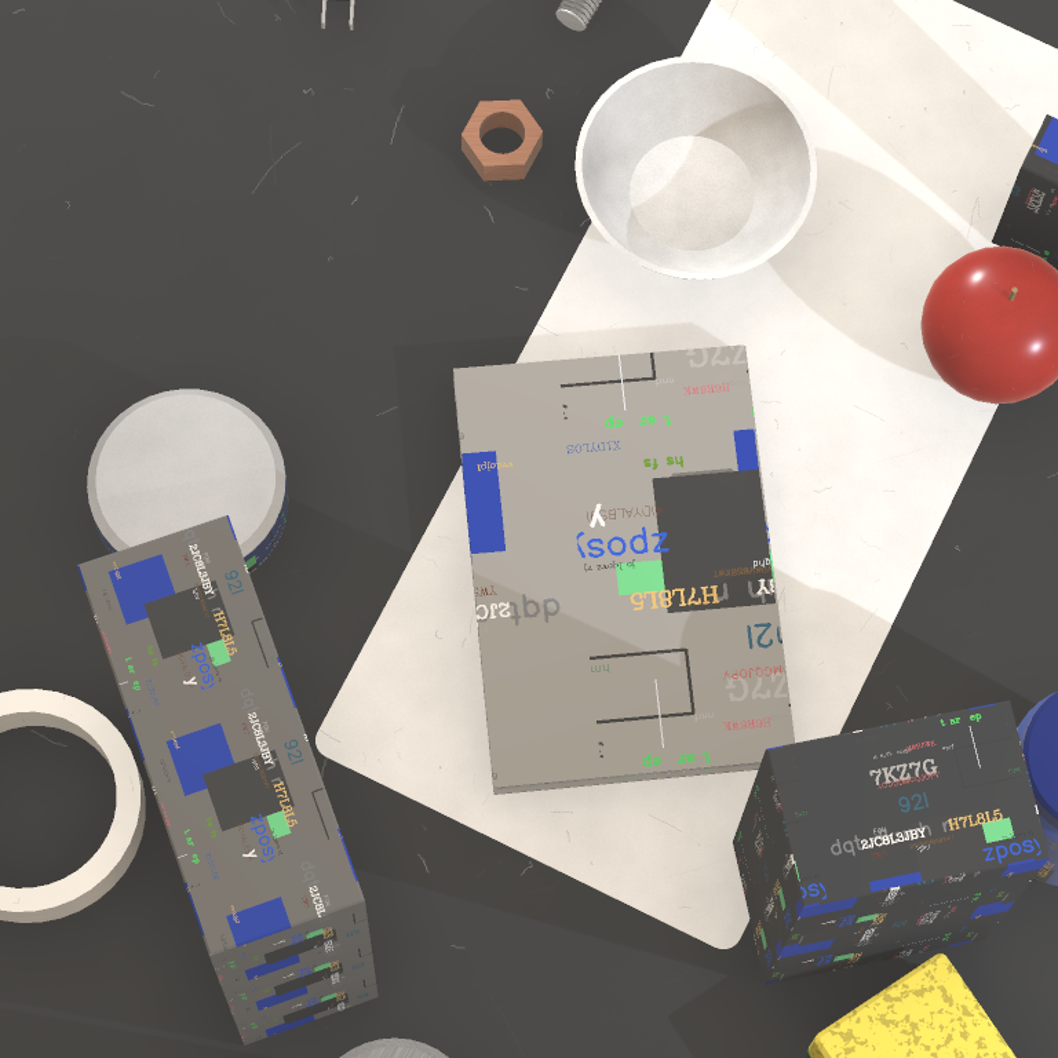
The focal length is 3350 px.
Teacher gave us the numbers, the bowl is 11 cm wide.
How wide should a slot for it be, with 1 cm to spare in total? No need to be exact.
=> 12 cm.
